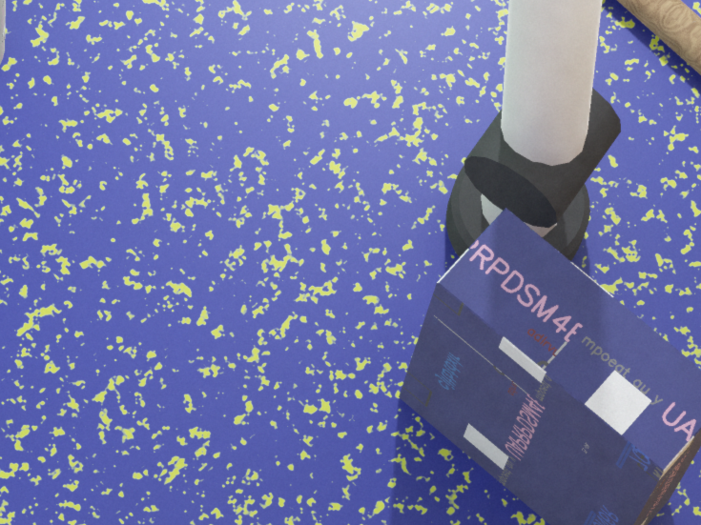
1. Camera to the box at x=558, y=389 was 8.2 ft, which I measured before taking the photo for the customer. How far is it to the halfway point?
4.1 ft.
